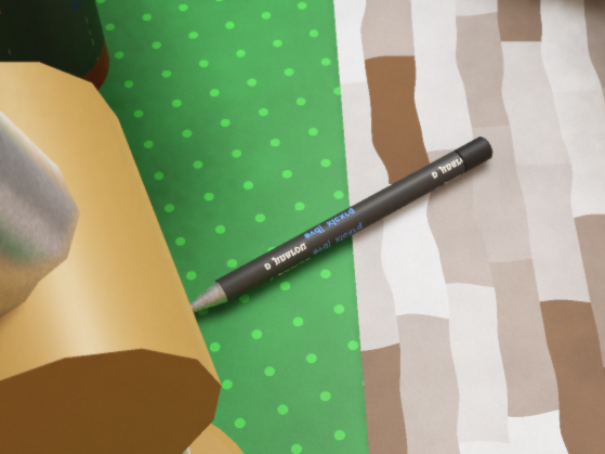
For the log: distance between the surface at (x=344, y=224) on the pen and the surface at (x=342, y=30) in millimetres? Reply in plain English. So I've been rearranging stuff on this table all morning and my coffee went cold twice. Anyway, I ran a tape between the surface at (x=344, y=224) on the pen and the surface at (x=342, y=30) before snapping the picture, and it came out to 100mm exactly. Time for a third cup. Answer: It's 100mm.
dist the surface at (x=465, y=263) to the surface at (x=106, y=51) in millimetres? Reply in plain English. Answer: It comes to 171mm.
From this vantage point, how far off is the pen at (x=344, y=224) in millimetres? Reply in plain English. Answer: The camera is 500mm from the pen at (x=344, y=224).
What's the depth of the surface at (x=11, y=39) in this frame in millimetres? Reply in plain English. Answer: Depth: 507mm.
